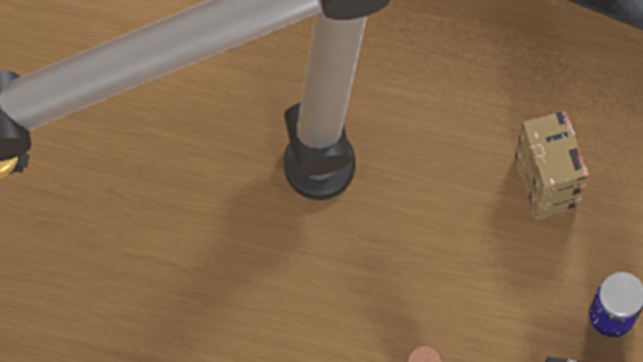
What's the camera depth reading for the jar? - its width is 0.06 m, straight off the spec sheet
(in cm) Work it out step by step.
Actual span ≈ 6.0 cm (from the question)
Opposite edges: (596, 294), (638, 315)
Span in pixels = √((638 - 596)² + (315 - 294)²) = 47 px
Focal length ≈ 1930 px
Depth = focal length · actual span / span in pixels = 1930 · 6.0 / 47 = 246.4 cm
